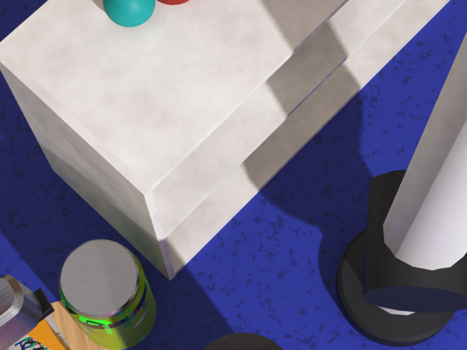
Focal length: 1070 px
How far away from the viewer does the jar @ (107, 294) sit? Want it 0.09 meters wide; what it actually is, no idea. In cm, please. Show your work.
Physical span ≈ 7.6 cm
Edge pixels: (67, 310), (146, 279)
Apparent span = √((146 − 67)² + (310 − 279)²) = 85 px
Distance from the camera = focal length × physical span / apparent span = 1070 × 7.6 / 85 = 95.7 cm
